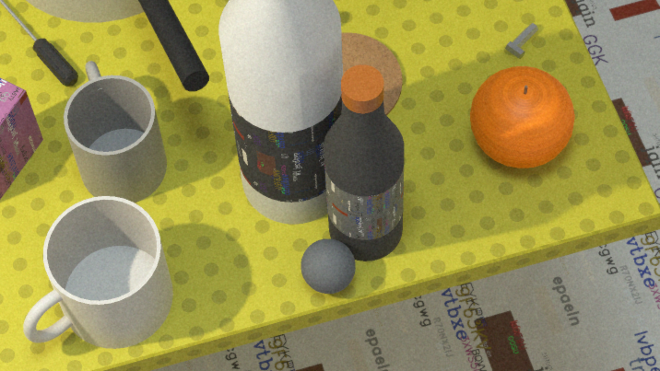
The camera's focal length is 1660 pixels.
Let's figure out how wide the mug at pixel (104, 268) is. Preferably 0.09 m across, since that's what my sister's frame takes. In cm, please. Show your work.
Distance from the camera: about 128.8 cm
Endpoints: (45, 267), (169, 276)
Apparent size = sqrt((169 - 45)^2 + (276 - 267)^2) = 124 px
Physical size = distance from the camera * apparent size / focal length = 128.8 * 124 / 1660 = 9.6 cm
